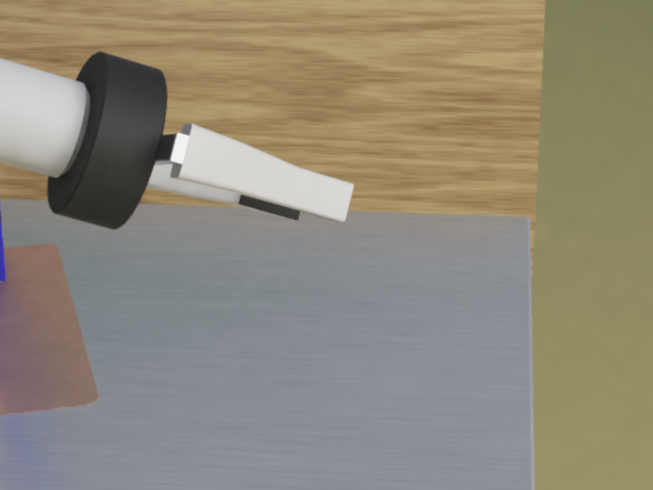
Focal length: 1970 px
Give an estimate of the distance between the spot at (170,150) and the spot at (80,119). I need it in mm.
45 mm.
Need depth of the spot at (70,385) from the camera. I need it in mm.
1245 mm.
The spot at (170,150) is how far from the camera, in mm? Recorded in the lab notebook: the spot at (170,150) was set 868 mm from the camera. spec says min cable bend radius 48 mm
868 mm.
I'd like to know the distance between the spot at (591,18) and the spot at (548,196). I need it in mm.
996 mm.
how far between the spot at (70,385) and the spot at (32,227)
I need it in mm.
260 mm.
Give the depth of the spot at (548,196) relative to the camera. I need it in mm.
3645 mm.
